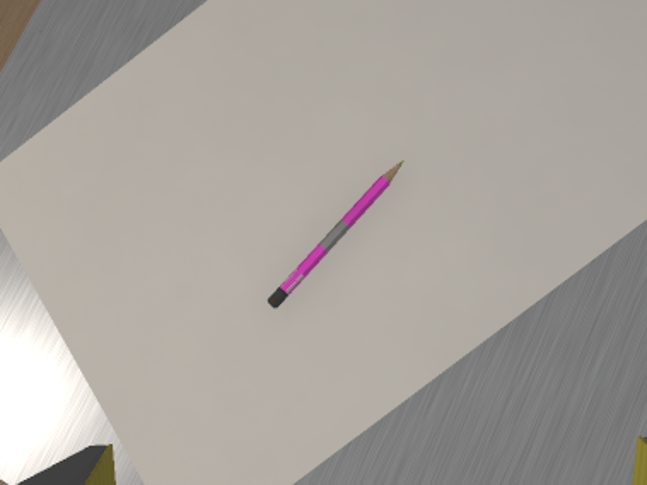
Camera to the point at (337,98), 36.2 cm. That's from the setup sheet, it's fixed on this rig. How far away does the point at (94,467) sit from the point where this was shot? 8.6 cm.
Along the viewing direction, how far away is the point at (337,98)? 36.2 cm.
